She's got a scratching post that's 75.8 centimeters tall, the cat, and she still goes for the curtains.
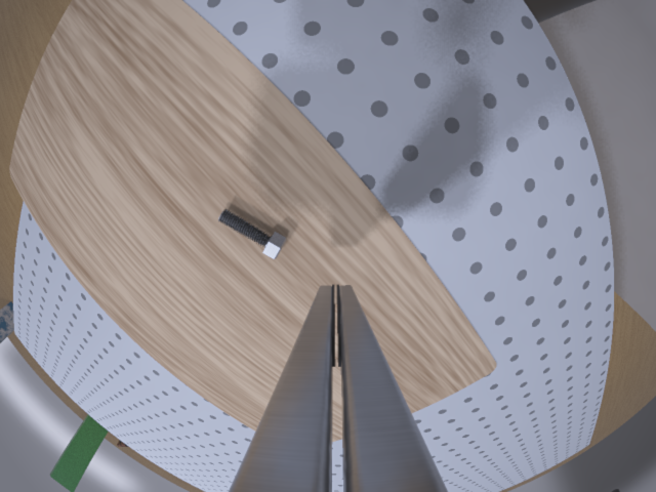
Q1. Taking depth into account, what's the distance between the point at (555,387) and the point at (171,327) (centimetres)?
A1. My estimate is 36.5 cm.

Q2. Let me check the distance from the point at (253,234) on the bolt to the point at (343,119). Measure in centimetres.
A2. My estimate is 7.2 cm.

